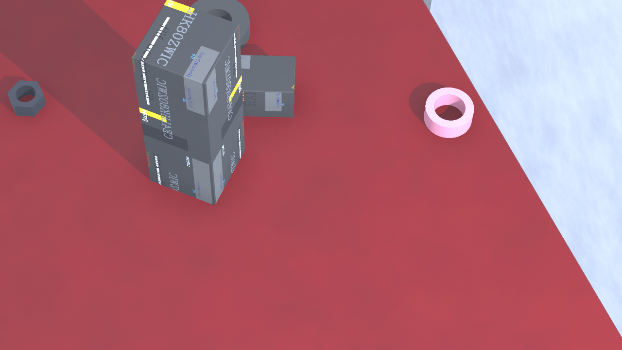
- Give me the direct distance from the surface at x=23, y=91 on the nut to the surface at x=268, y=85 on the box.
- 25 centimeters
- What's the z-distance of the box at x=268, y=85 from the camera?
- 138 centimeters
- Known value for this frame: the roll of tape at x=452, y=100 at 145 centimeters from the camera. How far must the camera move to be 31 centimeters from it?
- 114 centimeters
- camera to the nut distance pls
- 145 centimeters
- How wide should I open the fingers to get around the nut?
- 3 centimeters
